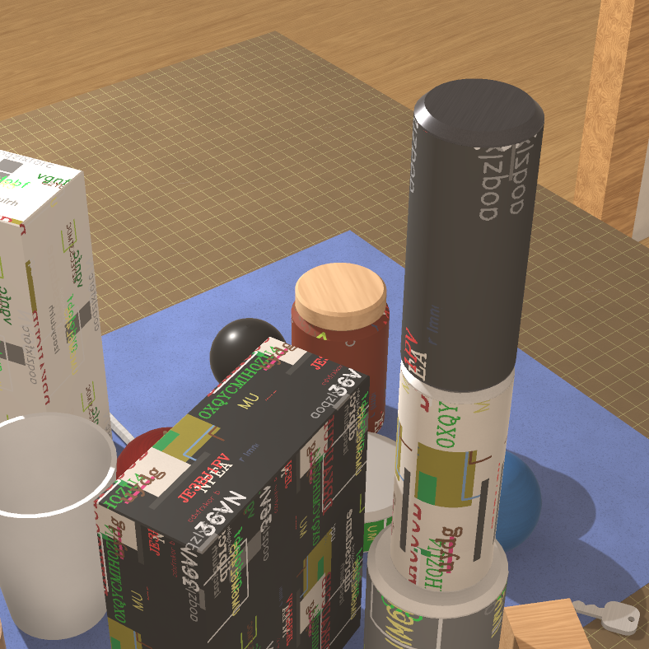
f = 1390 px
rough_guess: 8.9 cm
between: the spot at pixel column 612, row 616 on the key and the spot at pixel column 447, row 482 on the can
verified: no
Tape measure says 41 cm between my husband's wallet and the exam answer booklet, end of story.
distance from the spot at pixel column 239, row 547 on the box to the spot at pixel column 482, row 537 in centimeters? approx. 12.5 cm
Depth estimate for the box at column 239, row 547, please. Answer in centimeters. approx. 64.8 cm
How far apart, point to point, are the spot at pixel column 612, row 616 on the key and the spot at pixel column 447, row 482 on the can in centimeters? approx. 23.5 cm
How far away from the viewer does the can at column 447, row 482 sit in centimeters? approx. 65.9 cm
